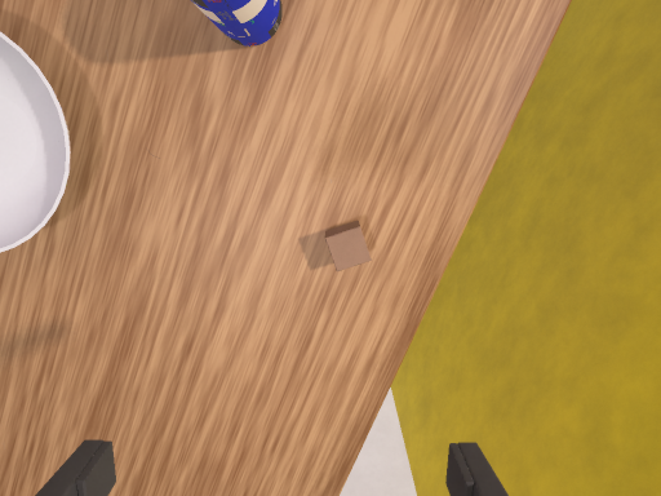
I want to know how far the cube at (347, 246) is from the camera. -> 0.38 meters
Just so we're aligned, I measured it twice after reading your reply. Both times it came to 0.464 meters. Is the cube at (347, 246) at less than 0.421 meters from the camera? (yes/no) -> No
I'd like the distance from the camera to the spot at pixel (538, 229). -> 1.026 meters
